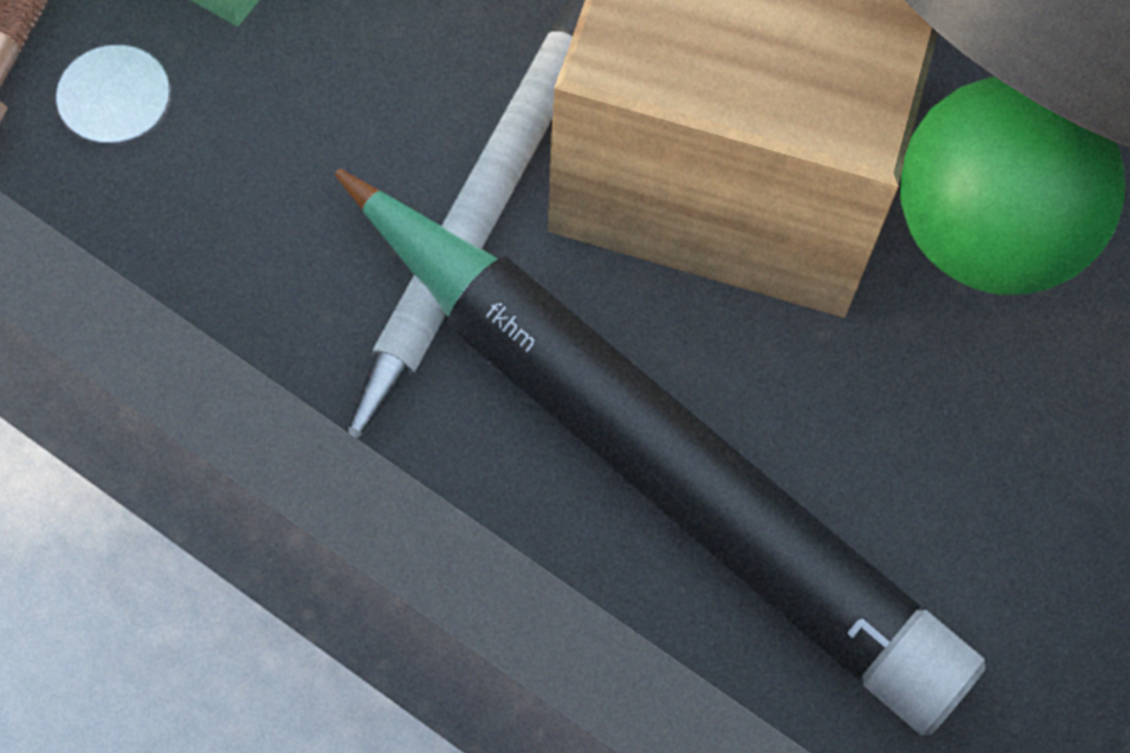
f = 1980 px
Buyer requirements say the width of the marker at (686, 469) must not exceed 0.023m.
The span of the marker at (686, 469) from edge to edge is 0.014m.
